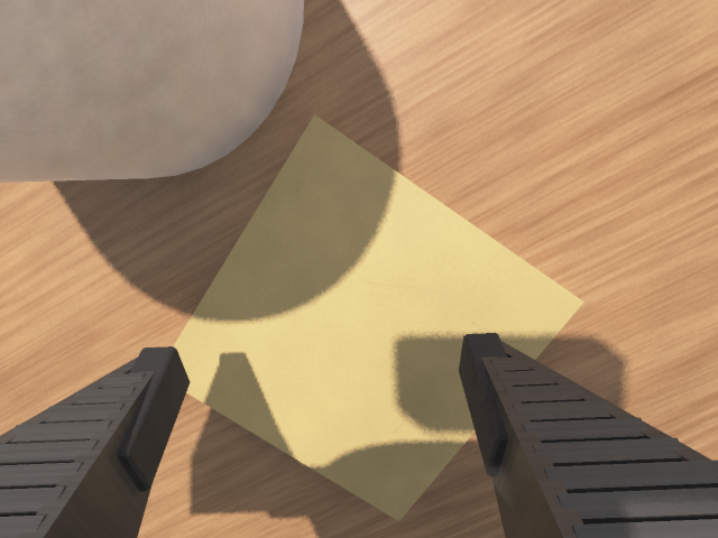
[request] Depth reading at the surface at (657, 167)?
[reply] 4.4 inches
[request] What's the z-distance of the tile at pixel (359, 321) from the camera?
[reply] 4.7 inches
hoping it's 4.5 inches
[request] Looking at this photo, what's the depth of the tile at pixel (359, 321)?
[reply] 4.7 inches
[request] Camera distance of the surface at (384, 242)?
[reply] 4.5 inches
